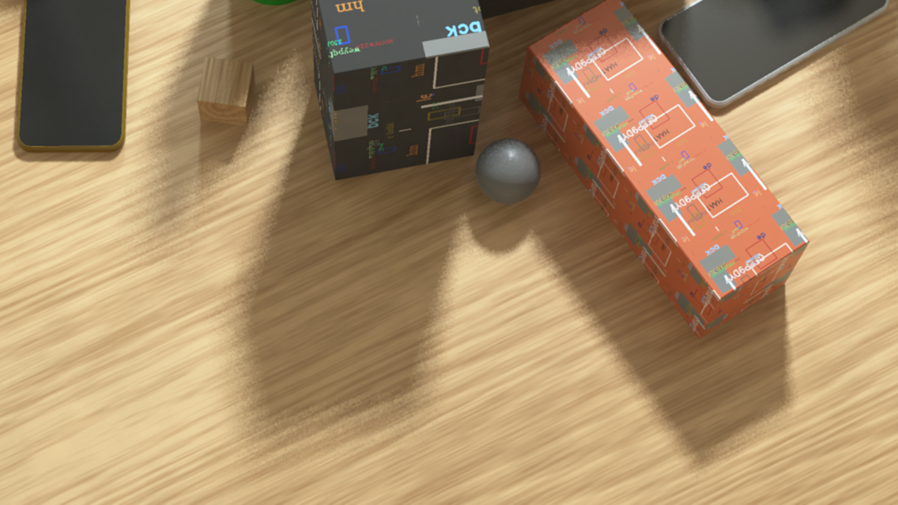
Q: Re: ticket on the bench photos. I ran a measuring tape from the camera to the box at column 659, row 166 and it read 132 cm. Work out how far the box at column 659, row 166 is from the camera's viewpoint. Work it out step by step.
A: Depth ≈ 132.0 cm (given)
So the depth is 132.0 cm.
